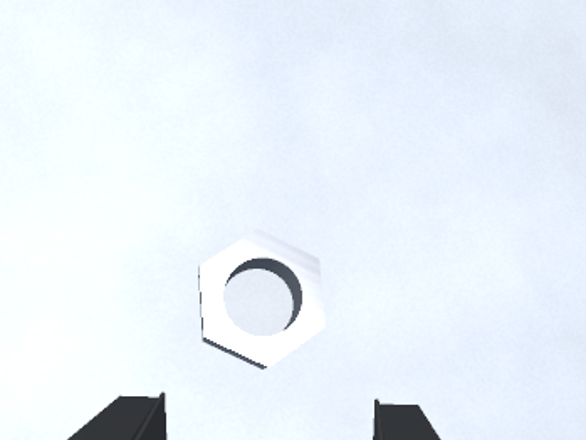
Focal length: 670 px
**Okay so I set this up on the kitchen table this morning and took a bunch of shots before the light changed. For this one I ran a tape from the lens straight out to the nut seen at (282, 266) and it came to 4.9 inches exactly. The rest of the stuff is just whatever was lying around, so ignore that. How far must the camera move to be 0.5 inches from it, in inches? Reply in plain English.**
That comes to 4.4 inches.

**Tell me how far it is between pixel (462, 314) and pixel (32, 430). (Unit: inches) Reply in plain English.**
Straight line: 3.3 inches.

